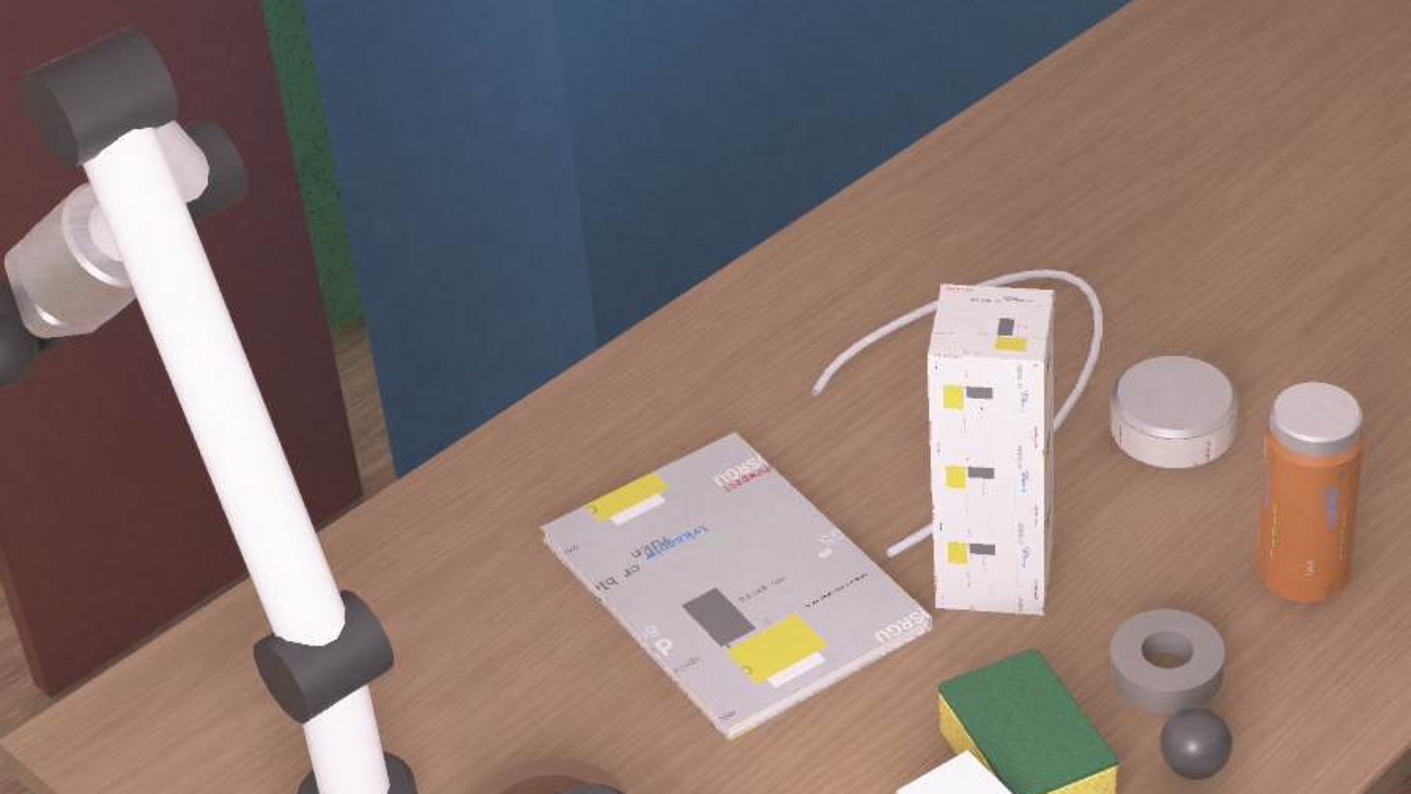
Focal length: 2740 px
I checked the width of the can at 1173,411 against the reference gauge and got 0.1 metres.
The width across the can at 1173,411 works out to 0.1 metres.
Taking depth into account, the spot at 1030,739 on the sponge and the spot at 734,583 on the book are 0.29 metres apart.
